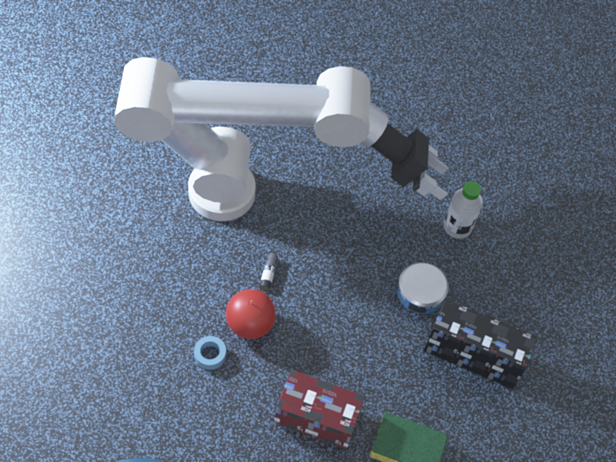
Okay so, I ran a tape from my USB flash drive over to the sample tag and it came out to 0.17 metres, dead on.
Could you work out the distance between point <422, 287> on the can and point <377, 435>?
I'd say 0.27 metres.

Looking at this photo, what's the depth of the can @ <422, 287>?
1.67 metres from the camera.

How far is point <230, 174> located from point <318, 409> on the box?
That's roughly 0.42 metres.

